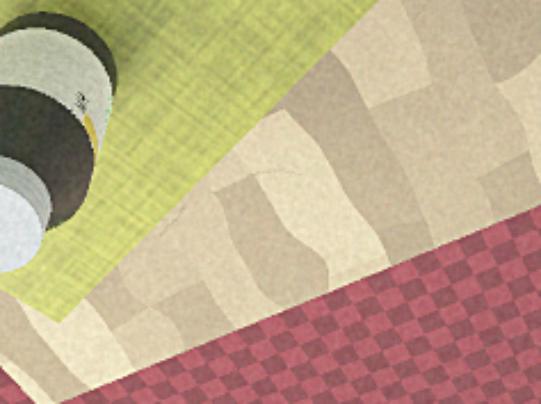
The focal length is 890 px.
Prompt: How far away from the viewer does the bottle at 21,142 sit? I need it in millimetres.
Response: 246

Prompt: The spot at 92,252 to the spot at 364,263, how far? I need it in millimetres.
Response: 111

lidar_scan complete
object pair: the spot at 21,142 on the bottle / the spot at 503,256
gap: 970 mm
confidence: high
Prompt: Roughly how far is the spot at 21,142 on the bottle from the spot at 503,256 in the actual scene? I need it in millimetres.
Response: 970

